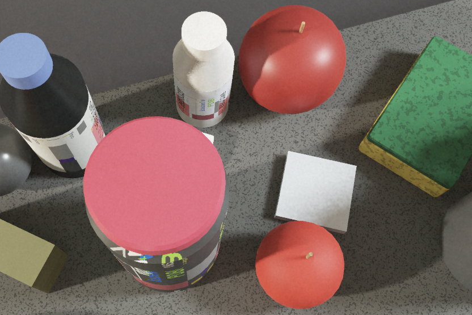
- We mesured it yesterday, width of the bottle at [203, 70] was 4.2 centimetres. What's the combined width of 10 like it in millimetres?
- 420 mm.
